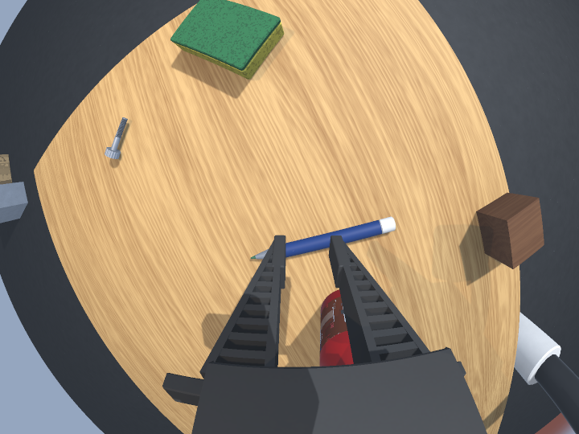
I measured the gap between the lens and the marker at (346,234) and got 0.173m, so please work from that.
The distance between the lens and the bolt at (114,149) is 0.185m.
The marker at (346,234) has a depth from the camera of 0.173m.
